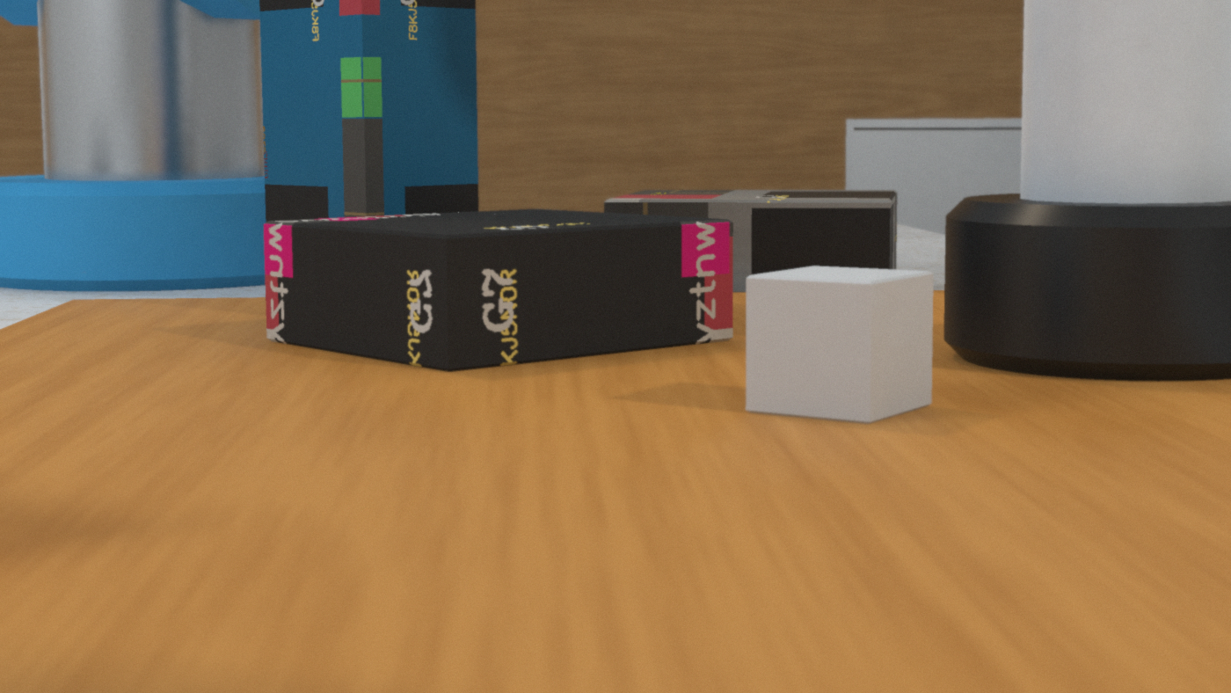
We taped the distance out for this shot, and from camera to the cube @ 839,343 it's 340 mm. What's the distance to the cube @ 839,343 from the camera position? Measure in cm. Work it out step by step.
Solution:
Depth = 34.0 cm (your figure)
So the depth is 34.0 cm.
